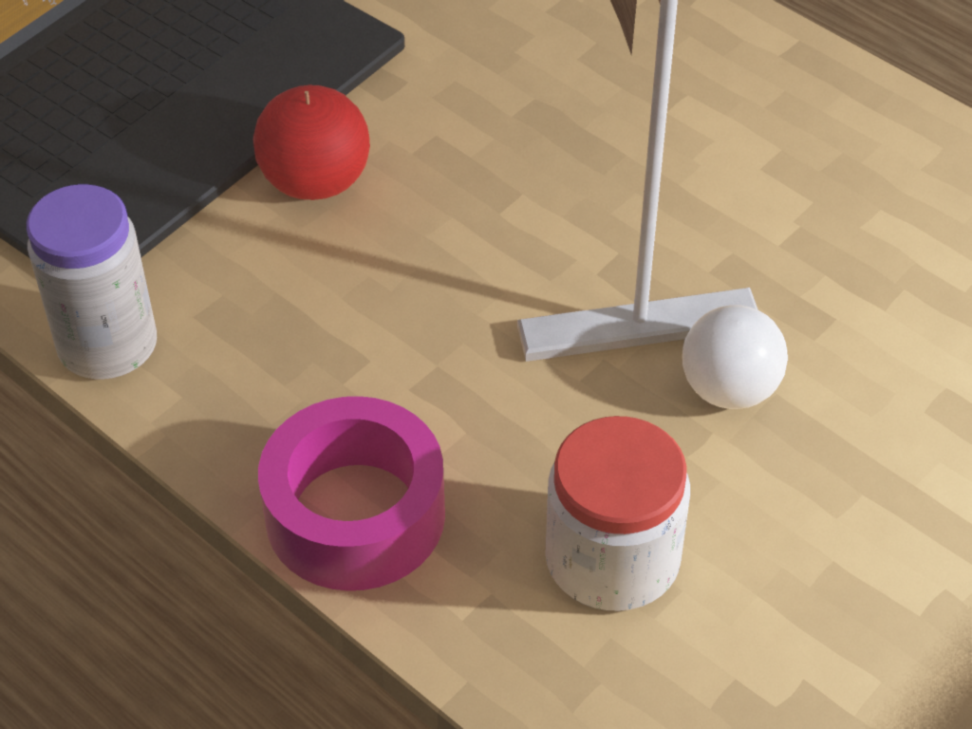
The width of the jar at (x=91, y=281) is 2.6 inches.
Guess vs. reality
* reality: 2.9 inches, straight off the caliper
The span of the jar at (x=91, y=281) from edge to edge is 2.9 inches.
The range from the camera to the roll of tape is 52.2 inches.
